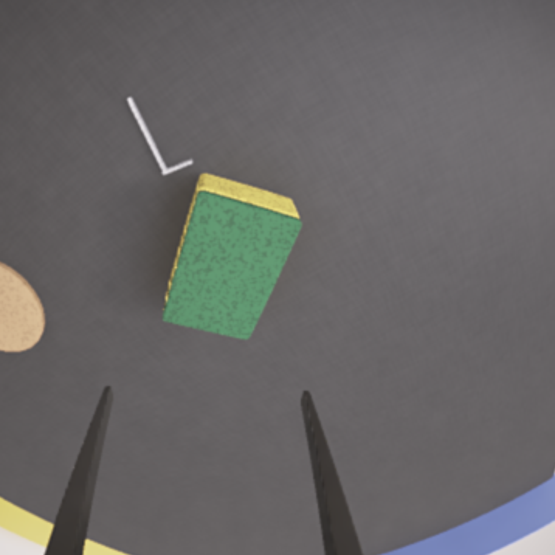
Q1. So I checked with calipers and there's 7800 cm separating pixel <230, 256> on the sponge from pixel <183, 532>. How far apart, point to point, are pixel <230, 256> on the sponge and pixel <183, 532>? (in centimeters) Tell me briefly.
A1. That 7800 cm doesn't fit this picture. I'd estimate 55.9 cm.

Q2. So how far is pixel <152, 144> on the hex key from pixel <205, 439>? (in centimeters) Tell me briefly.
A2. It comes to 29 cm.

